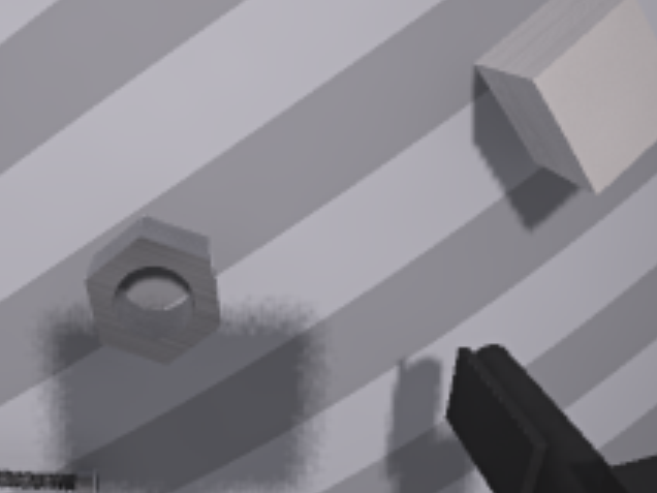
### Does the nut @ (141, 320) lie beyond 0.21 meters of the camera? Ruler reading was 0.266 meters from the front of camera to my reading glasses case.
no

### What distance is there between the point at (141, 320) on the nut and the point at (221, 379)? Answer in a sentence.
The straight-line distance between the point at (141, 320) on the nut and the point at (221, 379) is 0.027 meters.

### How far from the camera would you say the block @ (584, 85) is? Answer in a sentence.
The depth of the block @ (584, 85) is 0.123 meters.

